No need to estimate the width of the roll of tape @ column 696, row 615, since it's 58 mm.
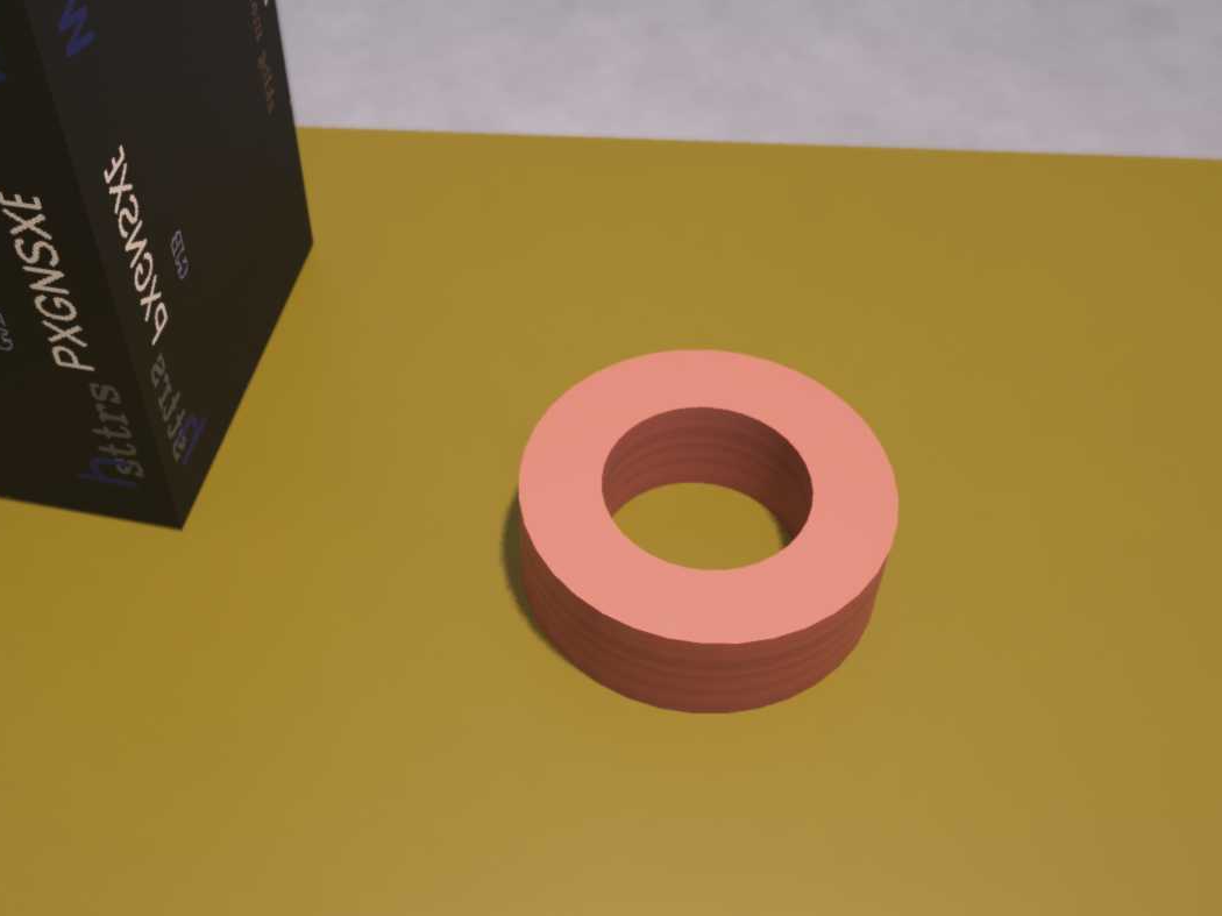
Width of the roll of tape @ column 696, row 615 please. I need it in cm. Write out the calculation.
True span ≈ 5.8 cm, as given
Answer: 5.8 cm
